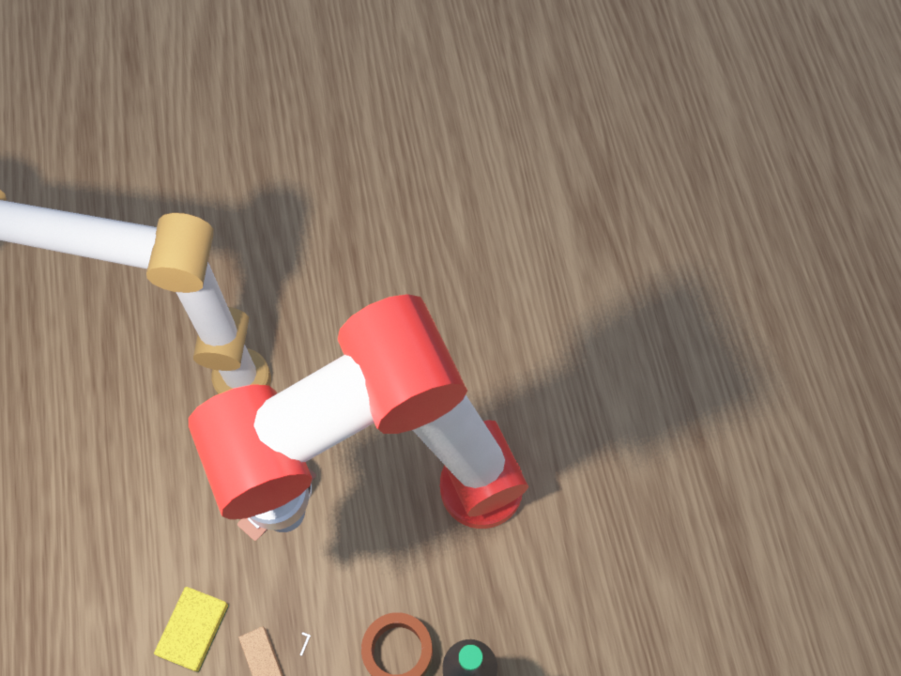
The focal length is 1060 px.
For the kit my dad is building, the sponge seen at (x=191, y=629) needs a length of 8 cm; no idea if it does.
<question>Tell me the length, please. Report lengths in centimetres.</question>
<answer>About 11 cm</answer>
